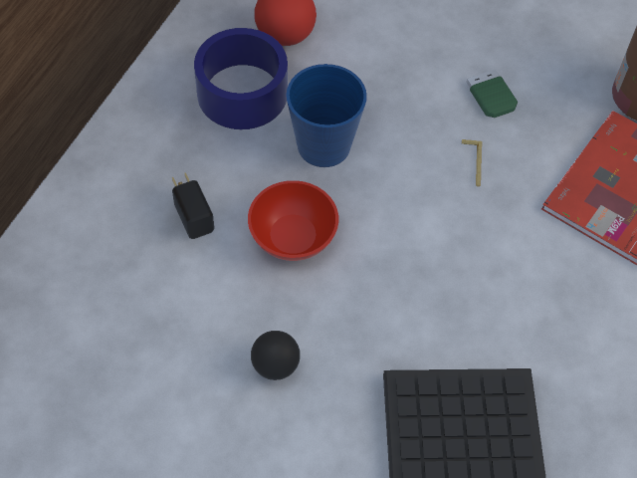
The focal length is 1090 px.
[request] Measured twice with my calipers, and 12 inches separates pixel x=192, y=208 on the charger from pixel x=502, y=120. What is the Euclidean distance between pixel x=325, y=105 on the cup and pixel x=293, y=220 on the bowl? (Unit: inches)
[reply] 4.5 inches.
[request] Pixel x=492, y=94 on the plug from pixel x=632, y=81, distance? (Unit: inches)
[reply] 5 inches.
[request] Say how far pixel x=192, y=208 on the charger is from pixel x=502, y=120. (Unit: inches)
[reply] 12 inches.
